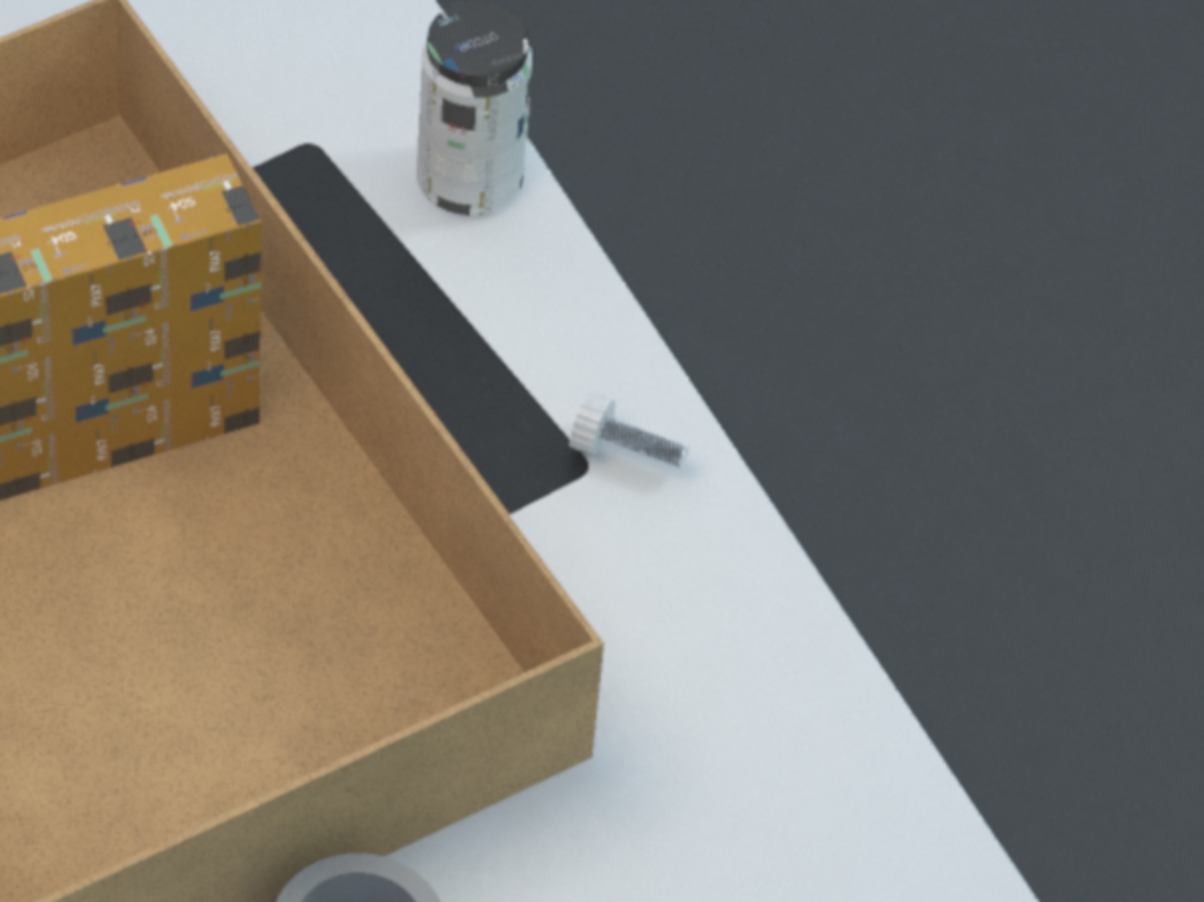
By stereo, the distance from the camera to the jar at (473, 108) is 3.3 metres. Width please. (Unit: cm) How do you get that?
Distance from the camera ~ 330.0 cm (as stated)
Opposite edges: (419, 105), (526, 110)
Apparent size = sqrt((526 - 419)**2 + (110 - 105)**2) = 107 px
Focal length ~ 4790 px
Real size = distance from the camera * apparent size / focal length = 330.0 * 107 / 4790 = 7.4 cm
